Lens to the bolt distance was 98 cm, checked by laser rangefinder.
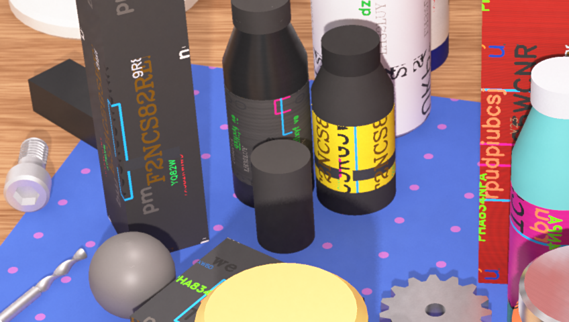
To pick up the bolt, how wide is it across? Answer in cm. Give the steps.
Depth: about 98.0 cm, as given
Endpoints: (8, 171), (50, 178)
Apparent size = sqrt((50 - 8)^2 + (178 - 171)^2) = 43 px
Focal length: about 1630 px
Actual size = depth * apparent size / focal length = 98.0 * 43 / 1630 = 2.6 cm
